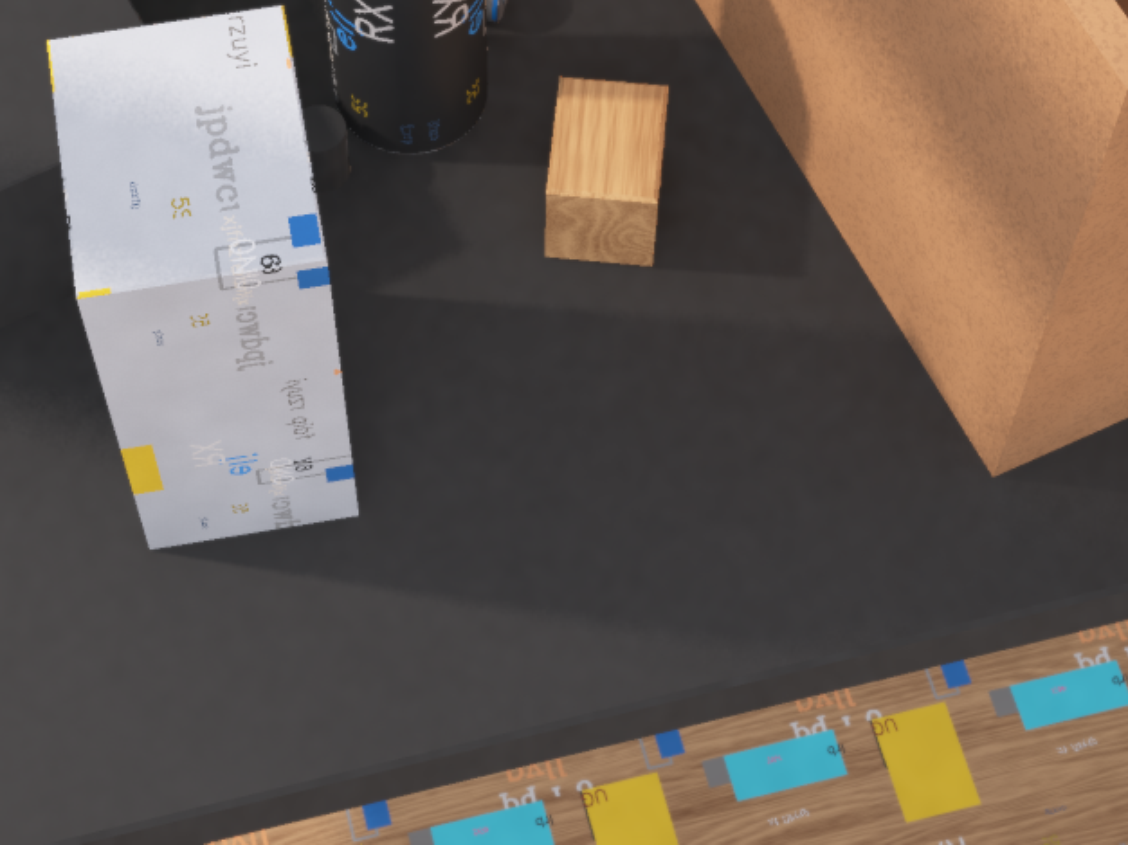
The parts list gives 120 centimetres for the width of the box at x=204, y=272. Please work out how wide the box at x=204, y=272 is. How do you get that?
120 centimetres can't be right, so I'll go by the picture.
Distance: about 71.3 cm
Edges: (76, 298), (327, 260)
Apparent span = sqrt((327 - 76)^2 + (298 - 260)^2) = 254 px
Focal length: about 2680 px
Real span = distance * apparent span / focal length = 71.3 * 254 / 2680 = 6.8 cm
